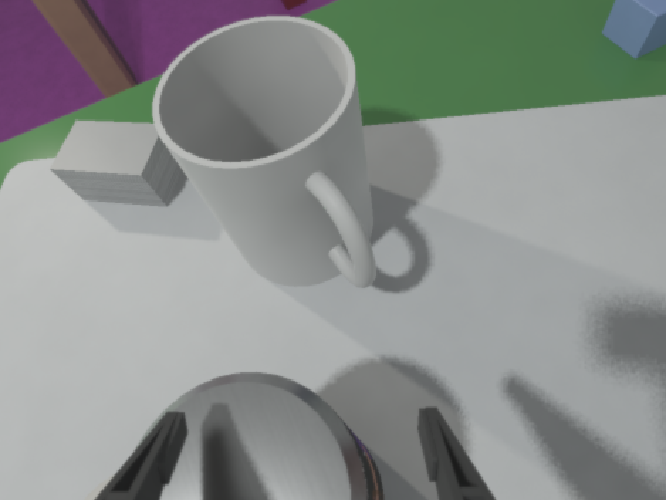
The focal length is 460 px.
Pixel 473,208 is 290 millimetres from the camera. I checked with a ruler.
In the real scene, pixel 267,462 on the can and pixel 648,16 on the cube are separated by 358 millimetres, point to point.
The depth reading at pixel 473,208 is 290 millimetres.
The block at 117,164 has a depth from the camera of 301 millimetres.
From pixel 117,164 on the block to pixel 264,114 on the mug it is 109 millimetres.
